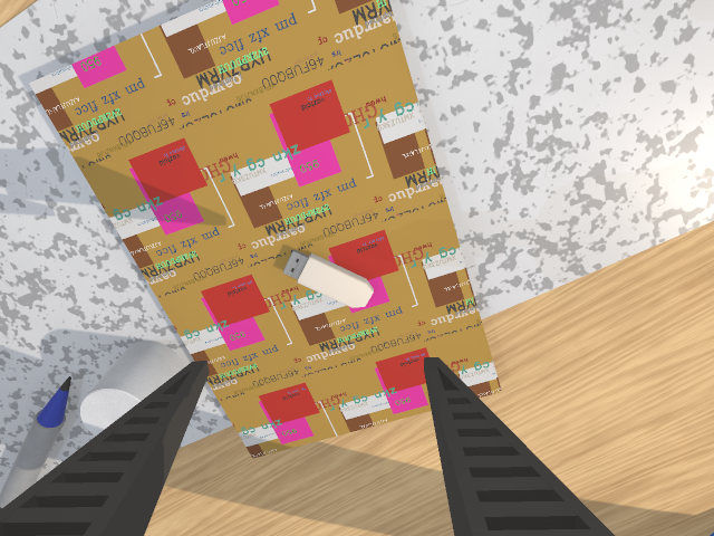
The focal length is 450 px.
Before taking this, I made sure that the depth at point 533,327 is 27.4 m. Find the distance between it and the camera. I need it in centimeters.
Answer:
27.4 m can't be right. It looks like about 27.4cm.
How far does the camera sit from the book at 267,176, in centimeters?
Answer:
22.6cm
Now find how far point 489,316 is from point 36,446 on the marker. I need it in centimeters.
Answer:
30.3cm
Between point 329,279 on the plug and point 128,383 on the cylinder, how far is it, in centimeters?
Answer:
12.3cm
